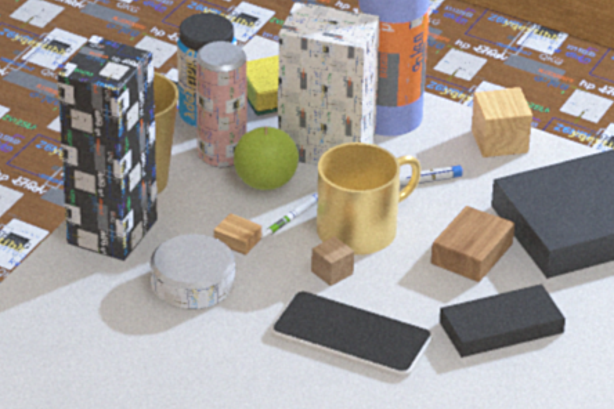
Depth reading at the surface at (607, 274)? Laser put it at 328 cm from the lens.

328 cm

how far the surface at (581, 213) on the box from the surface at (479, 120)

25 cm

